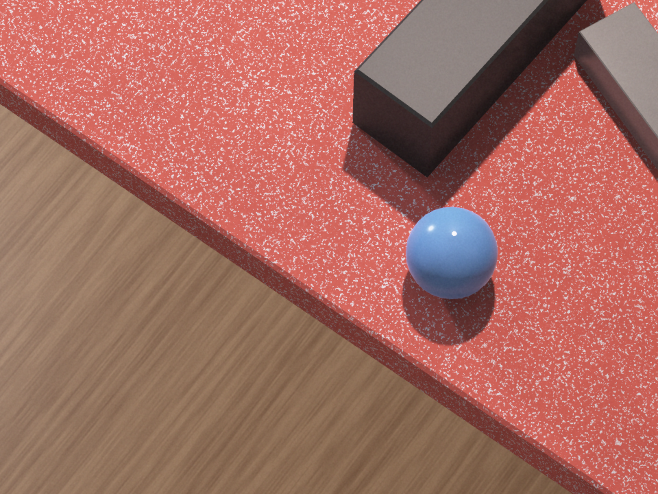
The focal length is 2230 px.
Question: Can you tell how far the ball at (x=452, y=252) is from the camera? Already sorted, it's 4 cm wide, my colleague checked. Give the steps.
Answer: Real span = 4.0 cm (from the question)
Edges: (406, 253), (497, 253)
Span in the image = 497 - 406 = 91 px
Distance = focal length * real span / span in the image = 2230 * 4.0 / 91 = 98.0 cm
